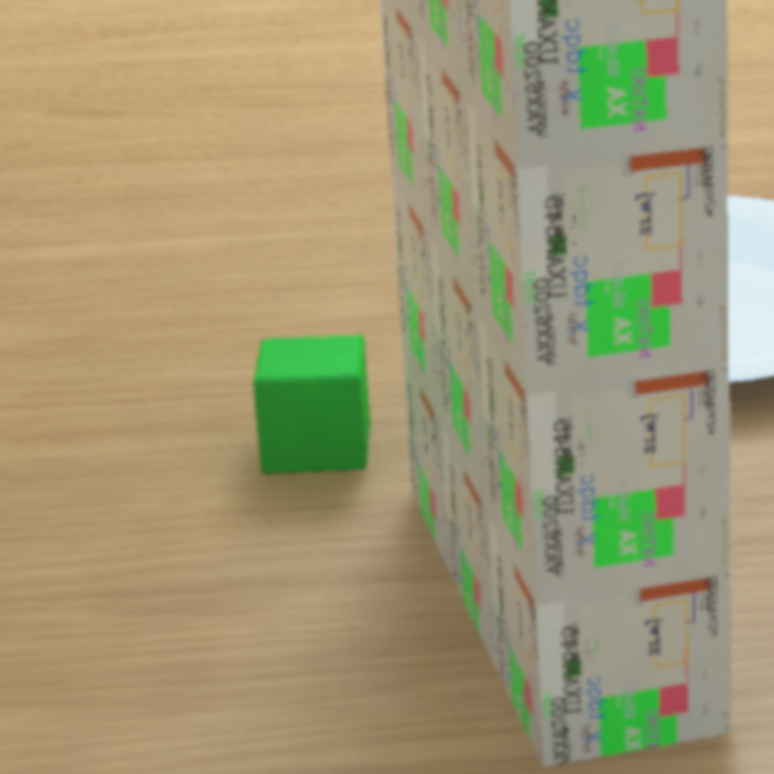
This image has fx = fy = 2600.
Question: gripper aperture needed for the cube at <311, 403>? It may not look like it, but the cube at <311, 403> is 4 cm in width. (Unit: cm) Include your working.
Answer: Actual span: about 4.0 cm (from the question)
No estimate is needed, so the answer is 4.0 cm.
